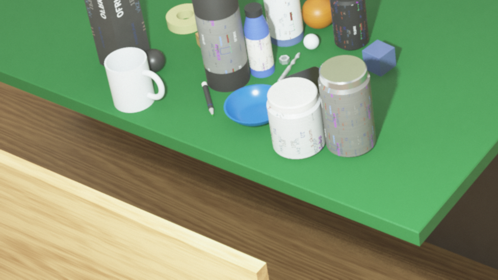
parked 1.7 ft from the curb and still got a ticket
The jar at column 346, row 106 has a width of 0.3 ft.
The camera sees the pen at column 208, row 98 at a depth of 7.8 ft.
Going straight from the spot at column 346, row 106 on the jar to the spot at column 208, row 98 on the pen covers 1 ft.
